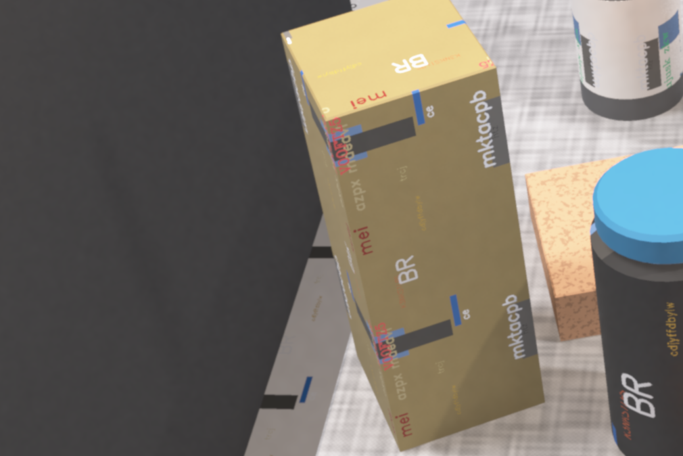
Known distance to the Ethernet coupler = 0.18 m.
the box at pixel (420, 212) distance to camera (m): 0.72
